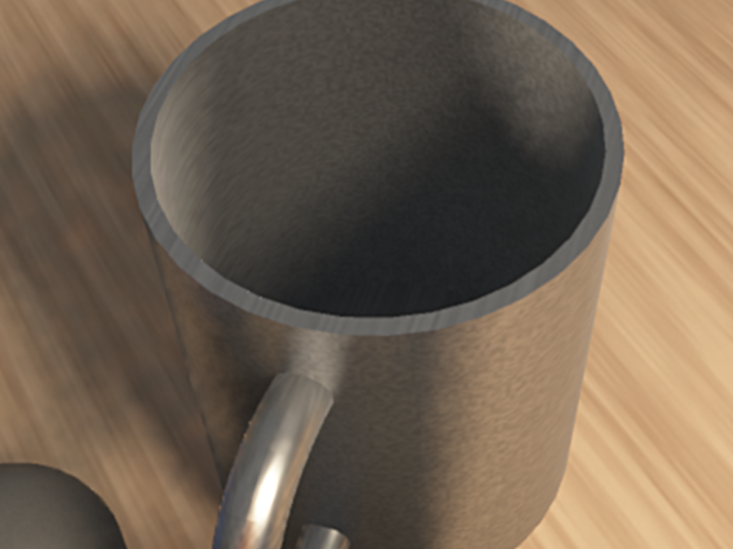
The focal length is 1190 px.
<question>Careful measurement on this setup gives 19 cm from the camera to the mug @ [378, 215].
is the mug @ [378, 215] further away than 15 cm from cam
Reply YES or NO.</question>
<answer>YES</answer>
